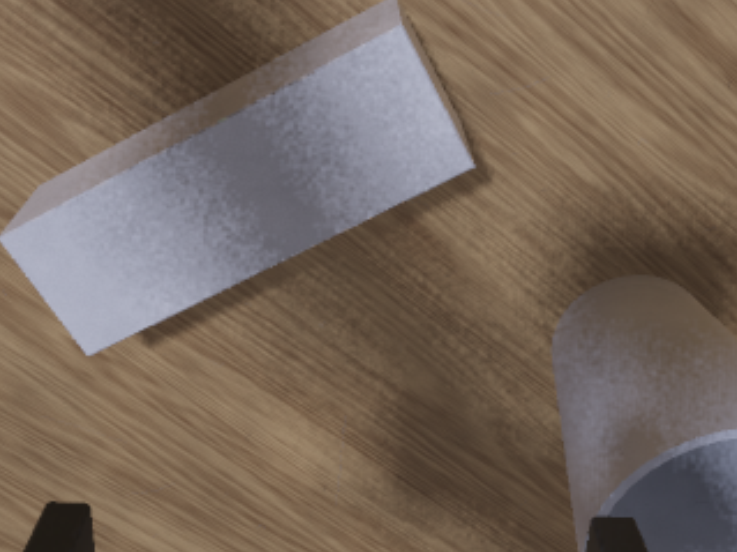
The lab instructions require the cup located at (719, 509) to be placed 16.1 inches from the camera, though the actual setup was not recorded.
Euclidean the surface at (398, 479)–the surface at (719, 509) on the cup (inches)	5
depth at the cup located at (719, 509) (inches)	13.1
